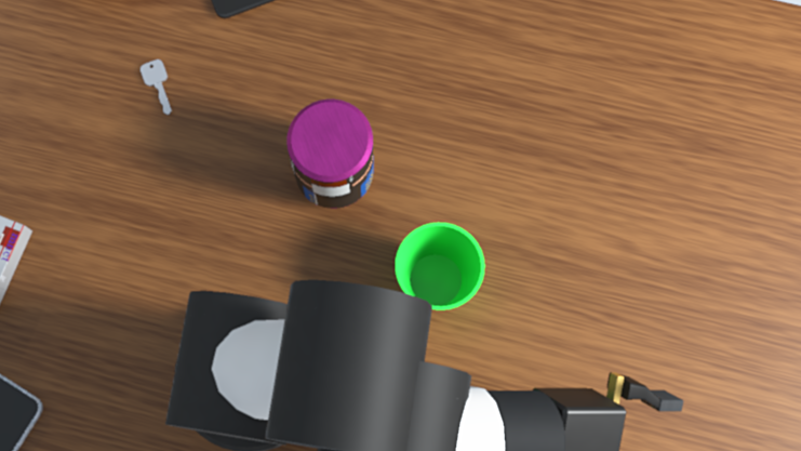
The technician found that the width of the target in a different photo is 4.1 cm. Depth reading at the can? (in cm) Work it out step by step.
Real span ≈ 7.1 cm
Edges: (289, 154), (372, 154)
Span in pixels = 372 − 289 = 83 px
Focal length ≈ 1170 px
Depth = focal length × real span ÷ span in pixels = 1170 × 7.1 ÷ 83 = 100.1 cm
